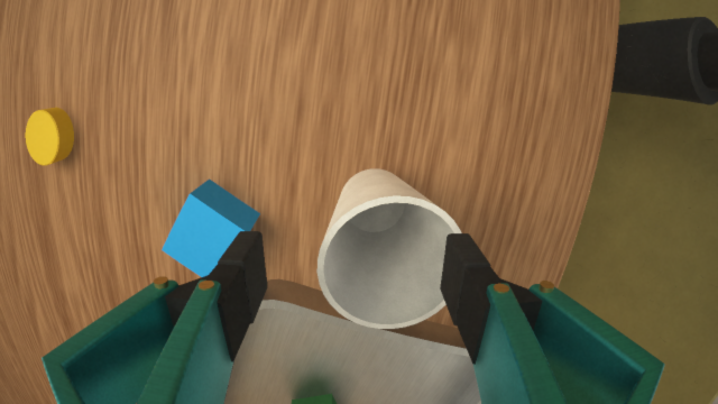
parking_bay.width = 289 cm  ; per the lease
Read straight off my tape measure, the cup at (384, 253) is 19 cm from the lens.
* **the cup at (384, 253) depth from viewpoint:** 19 cm
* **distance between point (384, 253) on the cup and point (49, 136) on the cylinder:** 22.7 cm
